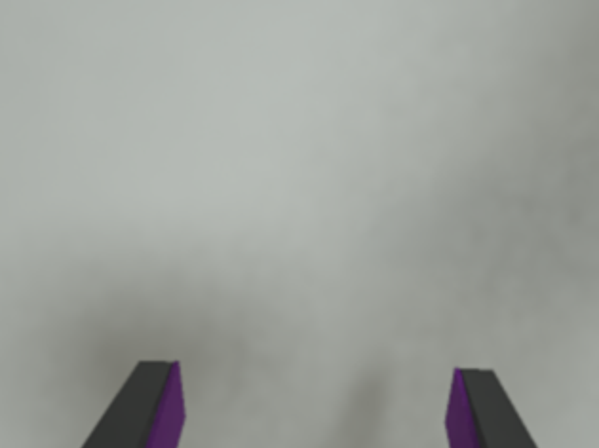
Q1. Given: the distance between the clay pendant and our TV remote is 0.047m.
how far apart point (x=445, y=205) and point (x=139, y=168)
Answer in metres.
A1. 0.089m

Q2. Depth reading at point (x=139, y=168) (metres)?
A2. 0.177m

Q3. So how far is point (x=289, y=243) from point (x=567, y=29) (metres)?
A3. 0.098m

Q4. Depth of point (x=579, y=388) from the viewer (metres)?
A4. 0.196m

